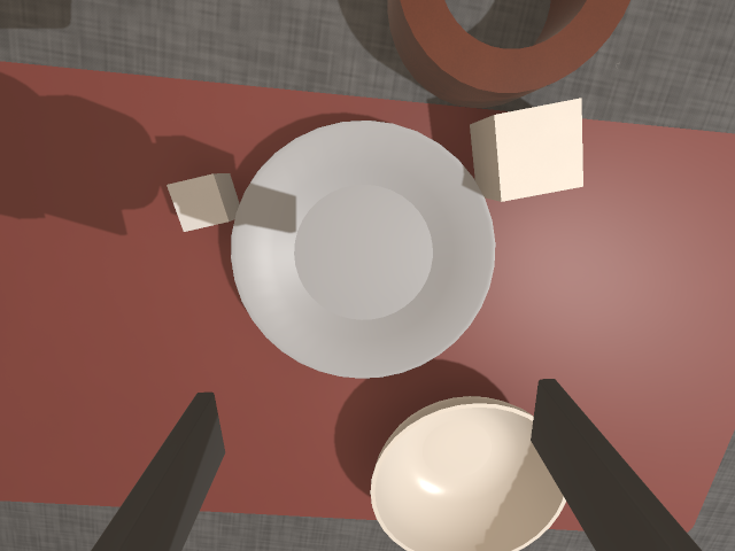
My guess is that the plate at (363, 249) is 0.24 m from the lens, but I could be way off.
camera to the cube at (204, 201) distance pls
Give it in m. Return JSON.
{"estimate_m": 0.217}

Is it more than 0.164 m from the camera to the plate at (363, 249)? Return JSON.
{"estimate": true}

